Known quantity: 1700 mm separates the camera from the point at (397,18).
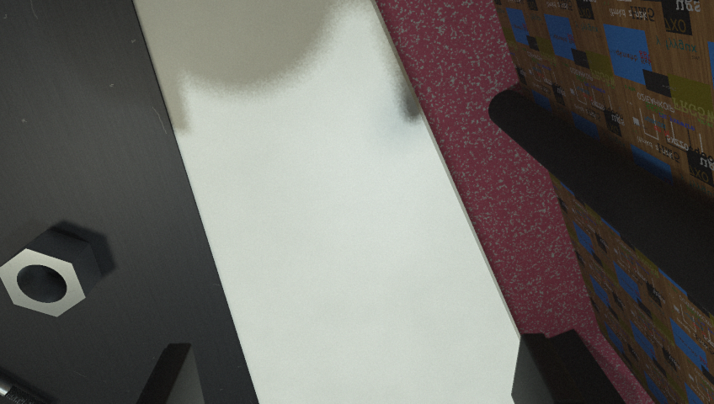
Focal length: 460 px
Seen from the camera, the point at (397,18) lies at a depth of 1700 mm.
